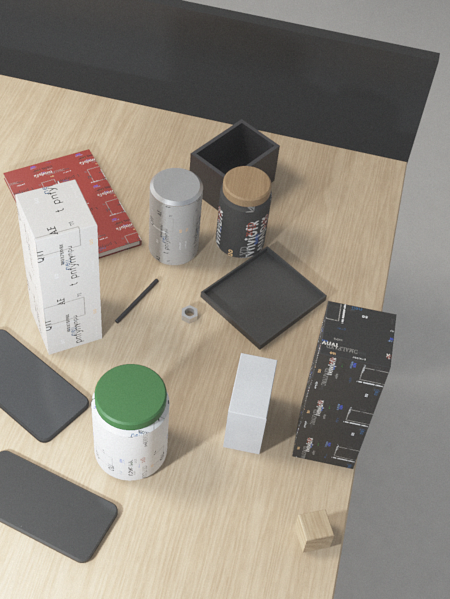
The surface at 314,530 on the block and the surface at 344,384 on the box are 169 millimeters apart.
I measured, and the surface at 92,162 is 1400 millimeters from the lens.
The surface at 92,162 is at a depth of 1400 millimeters.
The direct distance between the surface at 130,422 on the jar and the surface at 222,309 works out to 284 millimeters.
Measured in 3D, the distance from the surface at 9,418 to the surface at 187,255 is 319 millimeters.
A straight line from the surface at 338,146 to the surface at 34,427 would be 749 millimeters long.
